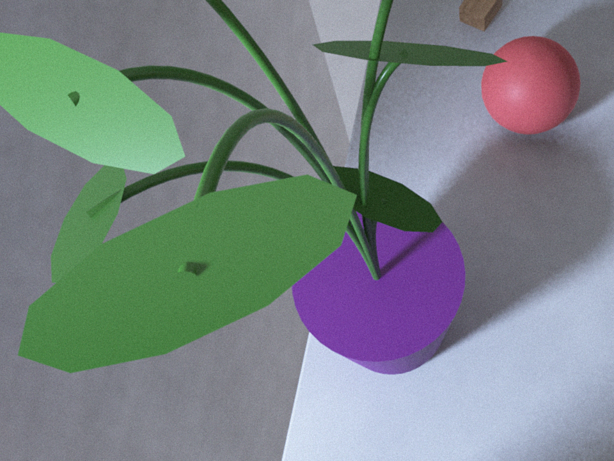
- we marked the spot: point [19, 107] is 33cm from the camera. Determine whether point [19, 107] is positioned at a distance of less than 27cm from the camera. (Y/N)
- N
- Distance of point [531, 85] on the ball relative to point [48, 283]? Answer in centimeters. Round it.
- 51cm
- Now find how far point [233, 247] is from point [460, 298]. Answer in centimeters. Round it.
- 43cm
